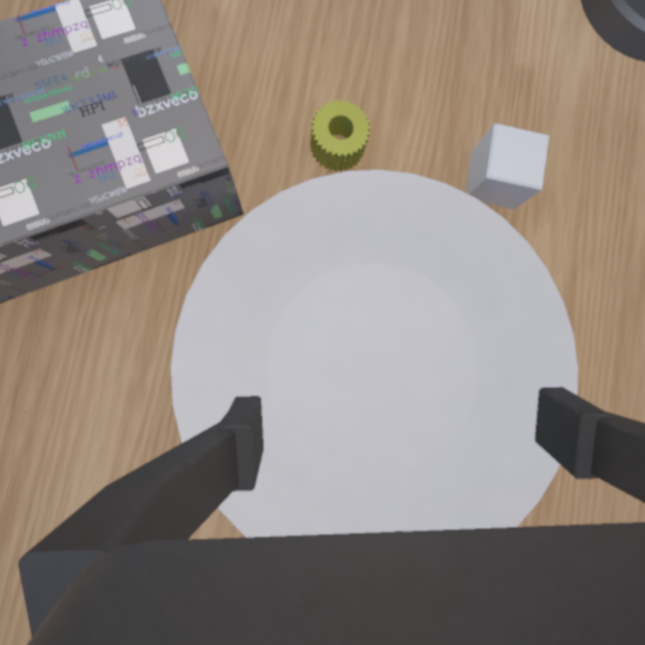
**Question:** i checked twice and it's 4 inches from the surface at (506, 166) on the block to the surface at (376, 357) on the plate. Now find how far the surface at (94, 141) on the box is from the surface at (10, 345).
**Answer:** Approx. 4 inches.

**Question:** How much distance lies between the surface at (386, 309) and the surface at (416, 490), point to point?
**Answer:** Approx. 3 inches.

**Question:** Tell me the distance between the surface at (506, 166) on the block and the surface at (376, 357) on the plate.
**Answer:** 4 inches.

